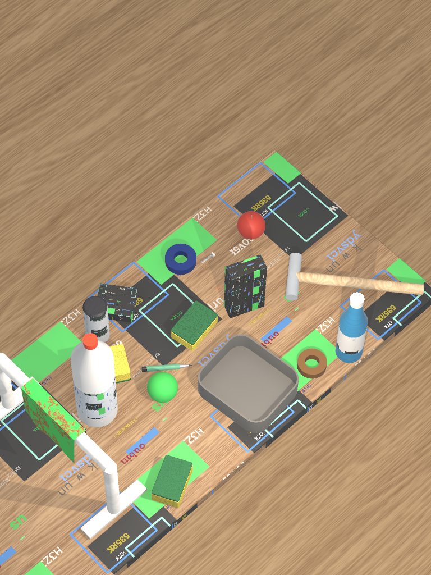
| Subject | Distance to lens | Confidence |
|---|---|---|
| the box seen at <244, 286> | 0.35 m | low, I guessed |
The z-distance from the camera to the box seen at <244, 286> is 3.88 m.
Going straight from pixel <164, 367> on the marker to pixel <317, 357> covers 0.34 m.
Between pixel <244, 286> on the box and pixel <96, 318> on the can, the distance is 0.33 m.
